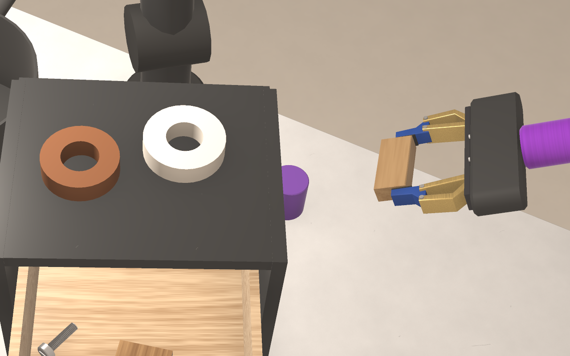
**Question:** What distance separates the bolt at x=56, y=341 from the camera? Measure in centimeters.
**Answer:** 89.7 centimeters

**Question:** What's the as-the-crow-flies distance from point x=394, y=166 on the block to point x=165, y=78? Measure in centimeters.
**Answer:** 26.7 centimeters

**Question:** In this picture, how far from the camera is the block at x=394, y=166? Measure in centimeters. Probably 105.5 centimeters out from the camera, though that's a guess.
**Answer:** 108.9 centimeters

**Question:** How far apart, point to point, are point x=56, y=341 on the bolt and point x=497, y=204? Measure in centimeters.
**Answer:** 42.6 centimeters

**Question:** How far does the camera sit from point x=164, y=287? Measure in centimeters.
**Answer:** 95.3 centimeters

